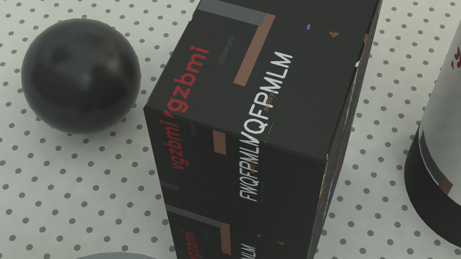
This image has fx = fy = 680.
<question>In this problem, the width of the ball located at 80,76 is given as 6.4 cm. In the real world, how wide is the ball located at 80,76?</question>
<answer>6.4 cm.</answer>
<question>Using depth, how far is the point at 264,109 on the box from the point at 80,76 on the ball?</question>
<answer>Approximately 16.6 cm.</answer>
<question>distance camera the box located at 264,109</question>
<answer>Approximately 21.9 cm.</answer>
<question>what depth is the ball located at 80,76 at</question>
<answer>Approximately 35.4 cm.</answer>
